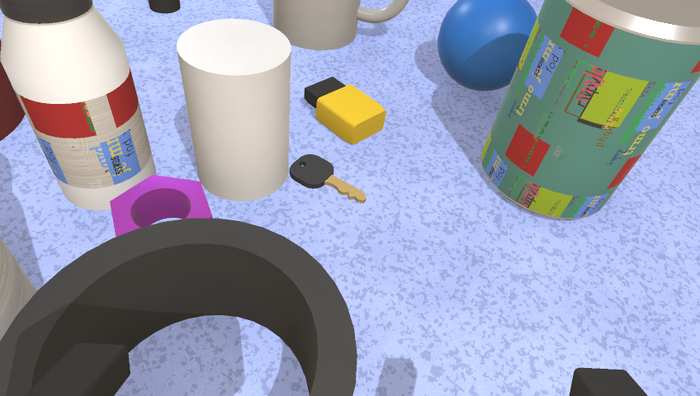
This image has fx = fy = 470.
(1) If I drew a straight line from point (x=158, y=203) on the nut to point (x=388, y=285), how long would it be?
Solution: ~4.4 inches.
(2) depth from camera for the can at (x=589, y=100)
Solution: ~7.9 inches.
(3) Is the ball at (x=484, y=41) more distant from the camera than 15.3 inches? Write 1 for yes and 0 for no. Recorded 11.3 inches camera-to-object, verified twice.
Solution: 0
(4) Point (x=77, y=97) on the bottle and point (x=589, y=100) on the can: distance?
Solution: ~8.2 inches.
